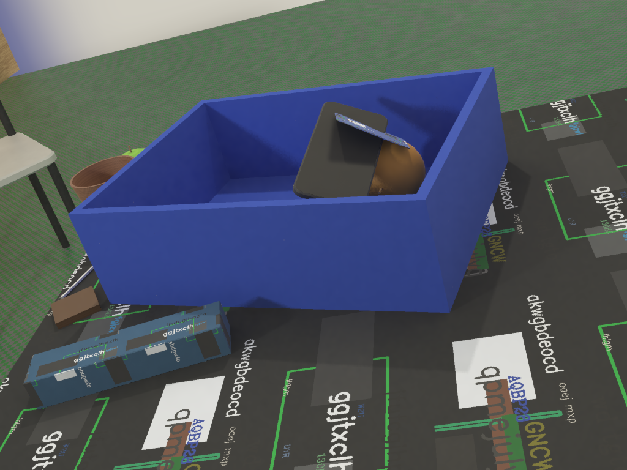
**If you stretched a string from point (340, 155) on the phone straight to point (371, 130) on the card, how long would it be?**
1.9 inches

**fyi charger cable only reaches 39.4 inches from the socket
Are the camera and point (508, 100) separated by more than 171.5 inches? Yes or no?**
no

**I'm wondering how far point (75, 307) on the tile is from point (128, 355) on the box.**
7.3 inches

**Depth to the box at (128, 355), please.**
29 inches

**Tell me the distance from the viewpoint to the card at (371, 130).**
34 inches

